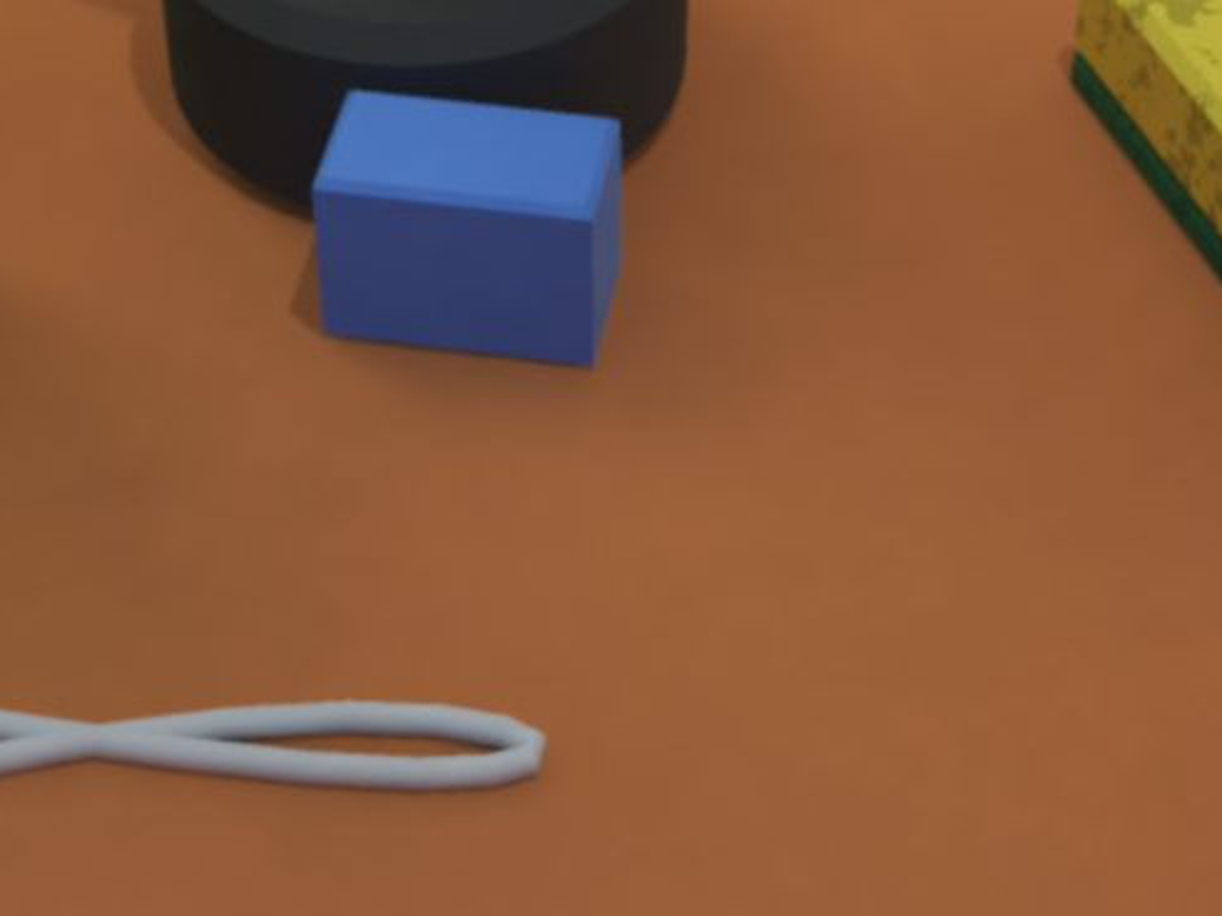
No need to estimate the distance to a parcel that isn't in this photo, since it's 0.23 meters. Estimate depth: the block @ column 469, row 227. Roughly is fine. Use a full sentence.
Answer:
The camera sees the block @ column 469, row 227 at a depth of 0.45 meters.
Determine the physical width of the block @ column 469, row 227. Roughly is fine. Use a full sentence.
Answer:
Measured across, the block @ column 469, row 227 comes to 0.04 meters.
